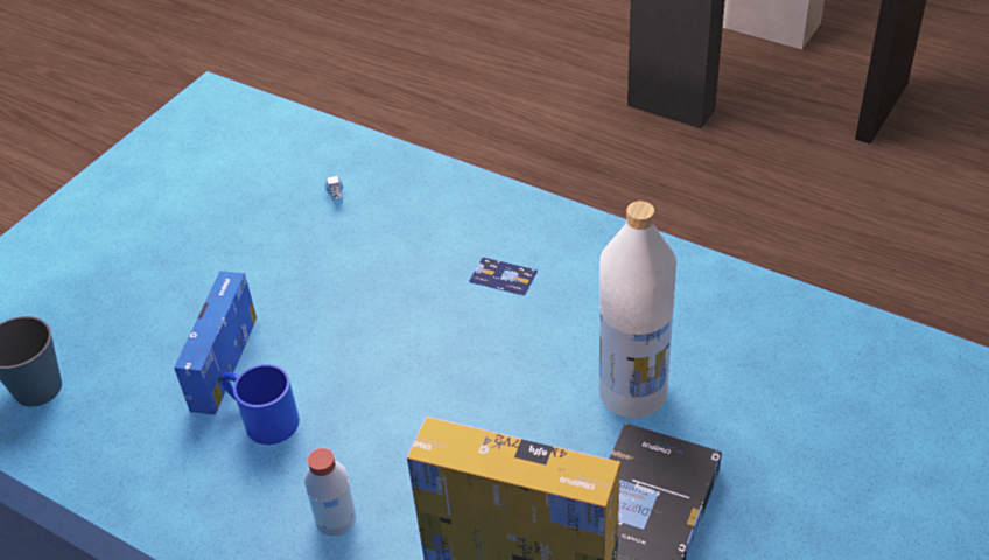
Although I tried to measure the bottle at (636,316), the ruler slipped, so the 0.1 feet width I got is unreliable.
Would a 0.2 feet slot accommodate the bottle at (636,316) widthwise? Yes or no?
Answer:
no
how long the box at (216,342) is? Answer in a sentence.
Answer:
Along its longest axis, the box at (216,342) measures 0.6 feet.
